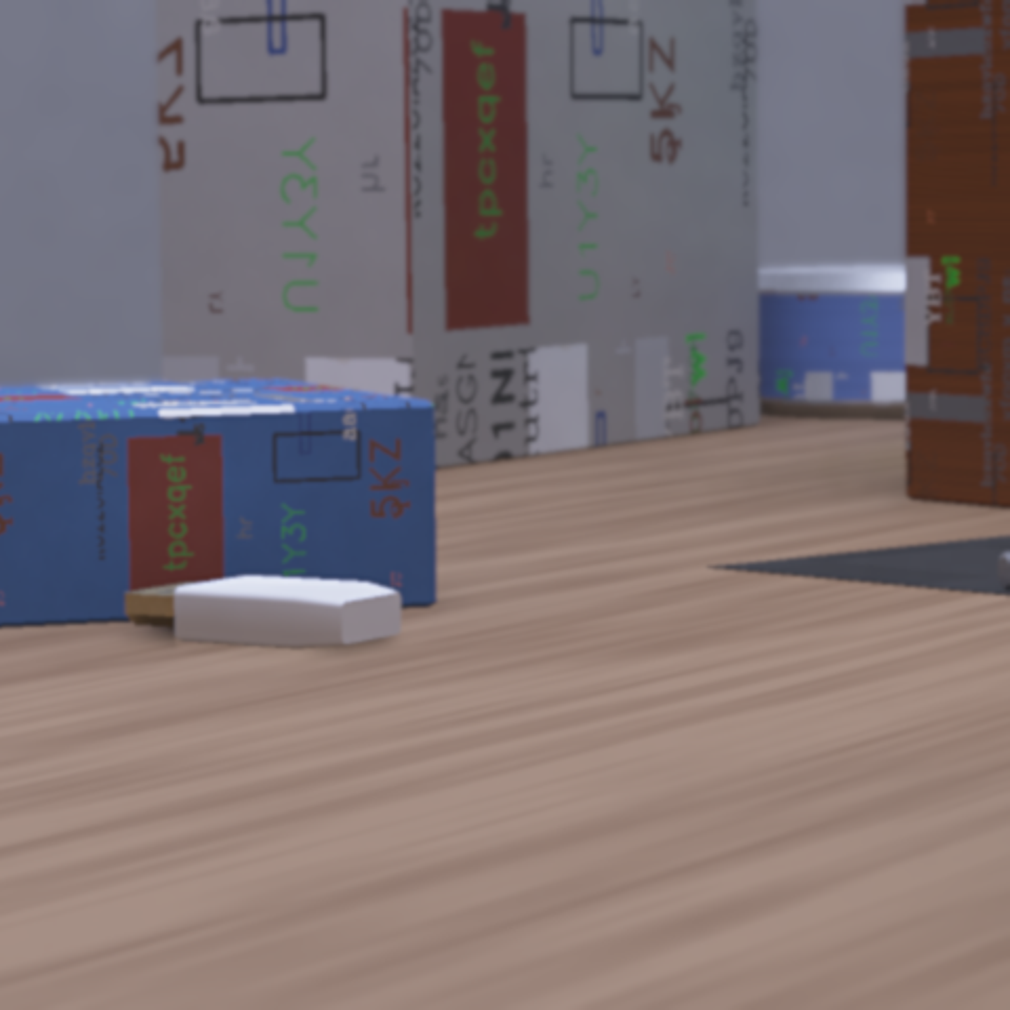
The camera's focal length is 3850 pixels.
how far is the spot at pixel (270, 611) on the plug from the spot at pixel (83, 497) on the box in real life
around 4 cm

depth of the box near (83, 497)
around 51.7 cm

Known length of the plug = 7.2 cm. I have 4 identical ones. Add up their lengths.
28.8 cm

